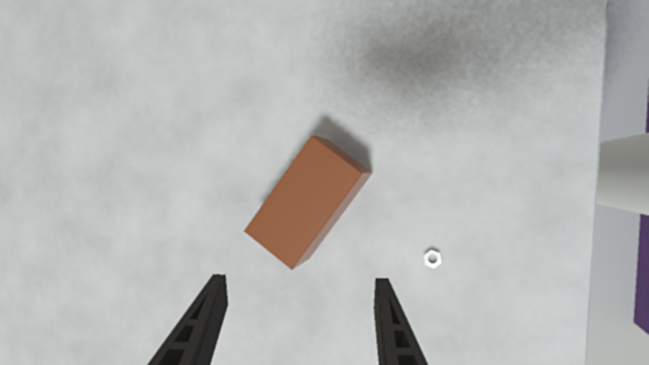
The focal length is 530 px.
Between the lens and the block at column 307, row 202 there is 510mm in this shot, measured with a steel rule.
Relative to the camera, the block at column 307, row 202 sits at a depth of 510mm.
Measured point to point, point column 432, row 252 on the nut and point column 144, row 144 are 351mm apart.
